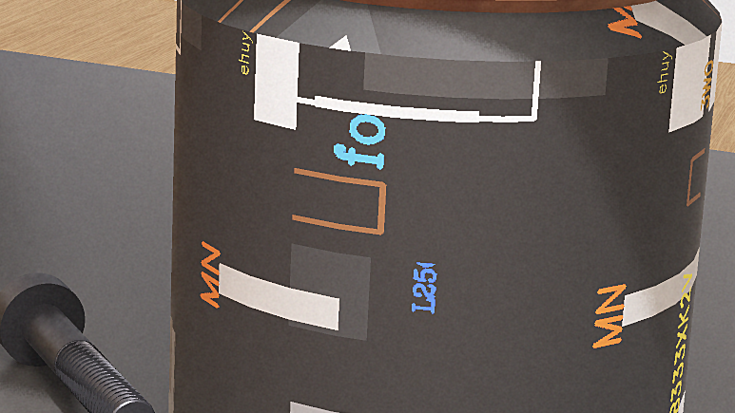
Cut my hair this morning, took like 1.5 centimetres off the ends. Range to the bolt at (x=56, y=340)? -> 32.1 centimetres from the camera.
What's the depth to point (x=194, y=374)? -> 27.1 centimetres from the camera.
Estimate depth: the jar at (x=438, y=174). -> The jar at (x=438, y=174) sits about 24.3 centimetres away.
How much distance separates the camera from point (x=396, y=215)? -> About 24.5 centimetres.
